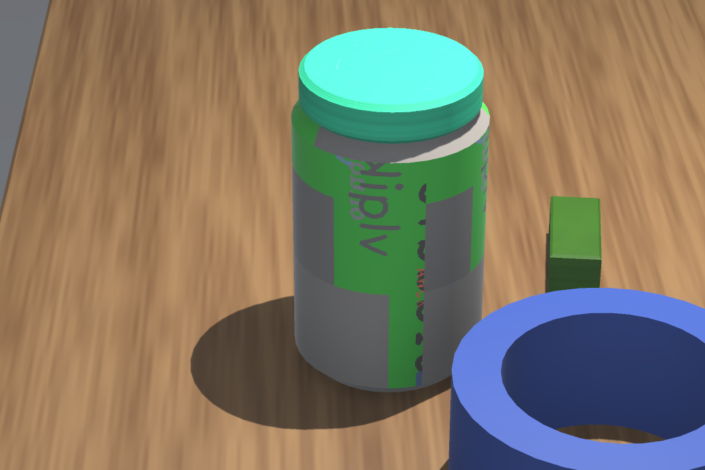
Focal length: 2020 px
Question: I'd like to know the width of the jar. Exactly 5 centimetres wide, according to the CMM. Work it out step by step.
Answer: Physical size = 5.0 cm (your figure)
There's nothing to calculate: the width is 5.0 cm.
